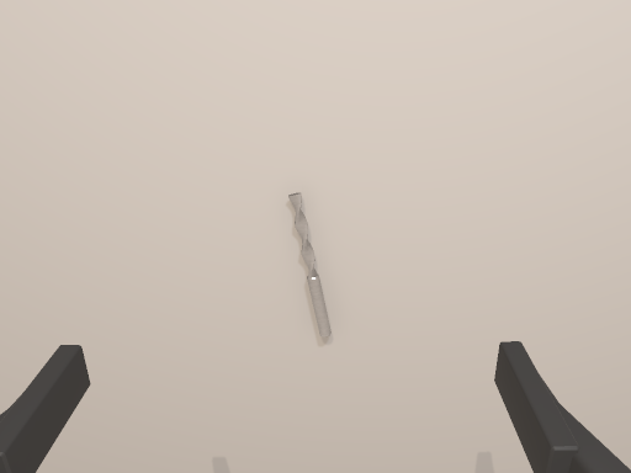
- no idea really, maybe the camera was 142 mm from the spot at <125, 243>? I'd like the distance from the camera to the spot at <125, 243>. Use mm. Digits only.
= 197
